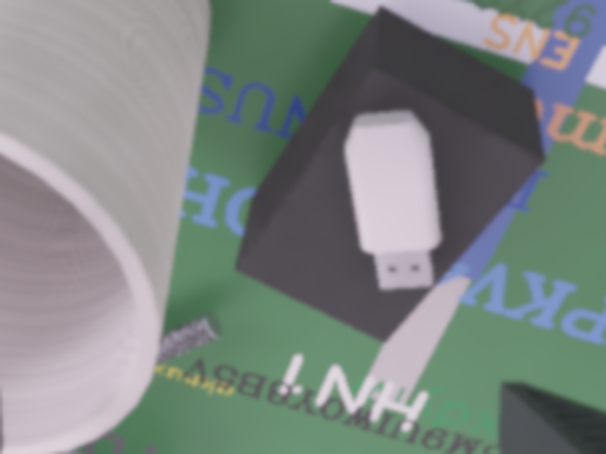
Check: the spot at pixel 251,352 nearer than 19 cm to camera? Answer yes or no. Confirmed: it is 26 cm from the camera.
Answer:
No
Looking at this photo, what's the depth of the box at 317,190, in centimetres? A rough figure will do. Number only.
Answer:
19
